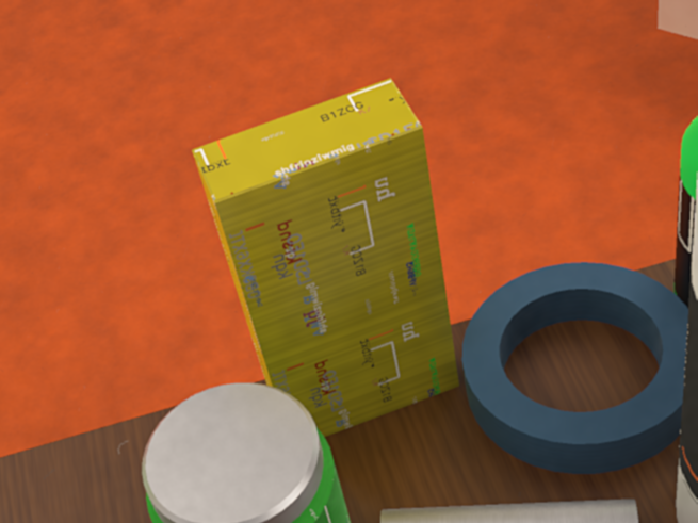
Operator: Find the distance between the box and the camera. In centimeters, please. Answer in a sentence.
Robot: Relative to the camera, the box sits at a depth of 56 centimetres.
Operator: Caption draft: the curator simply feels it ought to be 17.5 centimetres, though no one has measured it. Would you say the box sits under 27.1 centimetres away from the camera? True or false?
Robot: False
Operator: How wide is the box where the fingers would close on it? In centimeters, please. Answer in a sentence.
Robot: The width across the box works out to 9.1 centimetres.
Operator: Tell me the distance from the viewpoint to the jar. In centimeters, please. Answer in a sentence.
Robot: The camera sees the jar at a depth of 49.7 centimetres.
